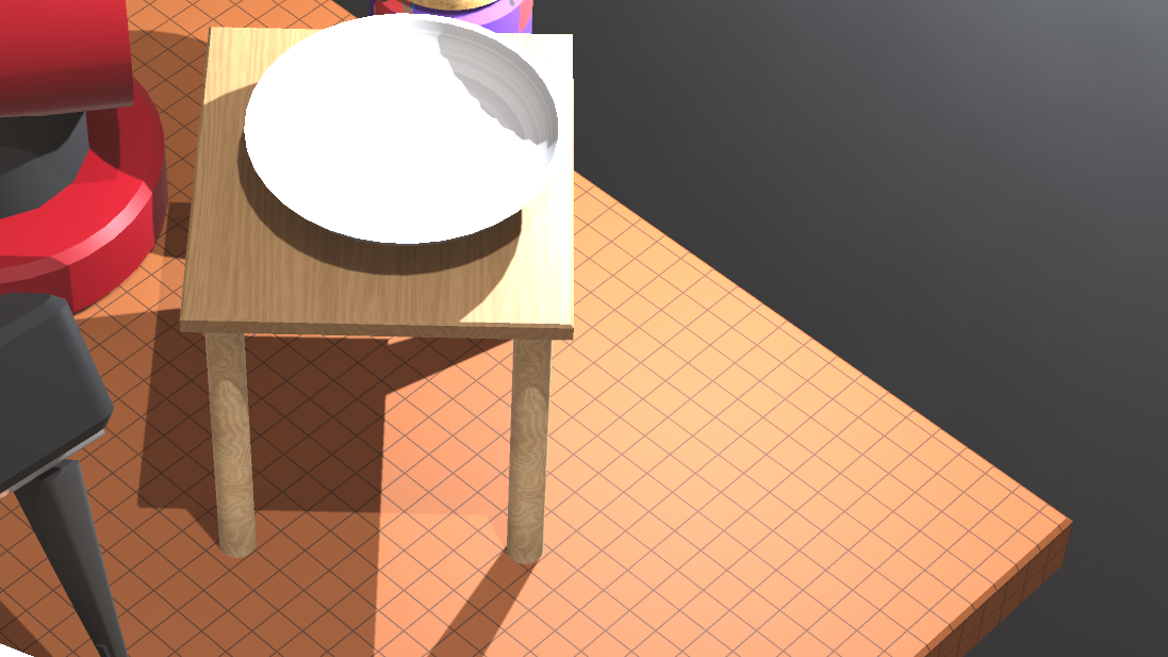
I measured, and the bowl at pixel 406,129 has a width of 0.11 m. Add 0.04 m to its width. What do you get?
0.15 m
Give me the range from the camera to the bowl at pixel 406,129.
~1.188 m
